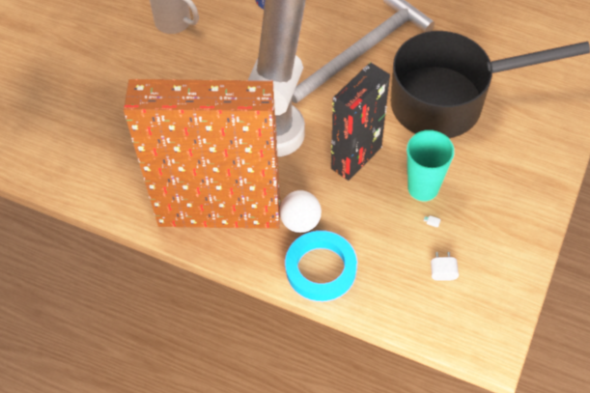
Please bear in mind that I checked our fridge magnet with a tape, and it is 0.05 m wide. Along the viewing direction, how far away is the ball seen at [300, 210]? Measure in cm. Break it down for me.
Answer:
Physical size: about 6.3 cm
Endpoints: (280, 210), (320, 210)
Size in the image = 320 - 280 = 40 px
Focal length: about 890 px
Depth = focal length * physical size / size in the image = 890 * 6.3 / 40 = 140.2 cm
